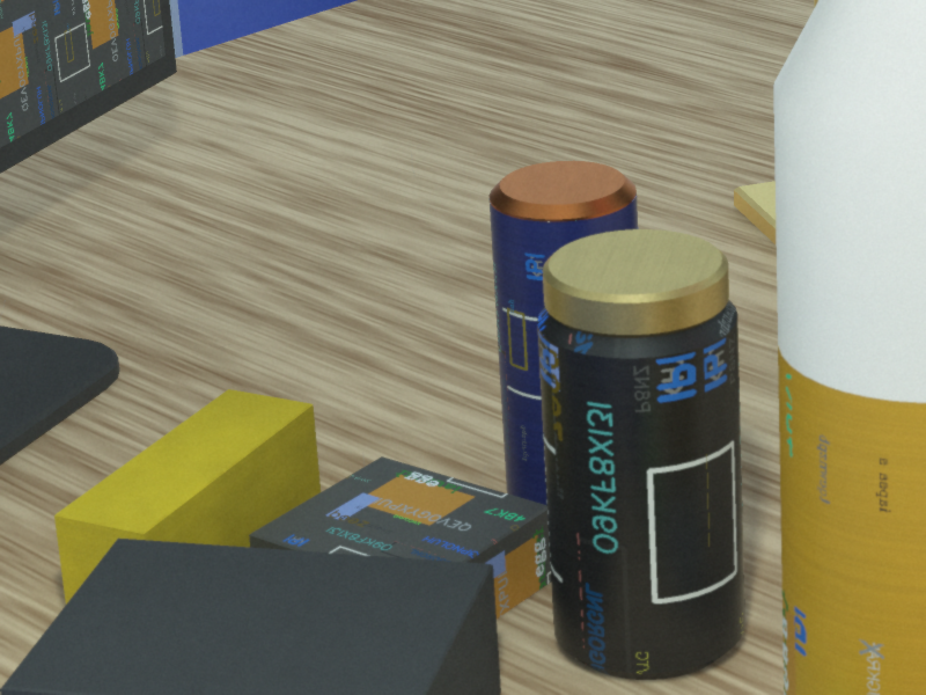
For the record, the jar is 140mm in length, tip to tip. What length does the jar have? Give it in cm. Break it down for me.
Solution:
True span = 14.0 cm (your figure)
So the length is 14.0 cm.
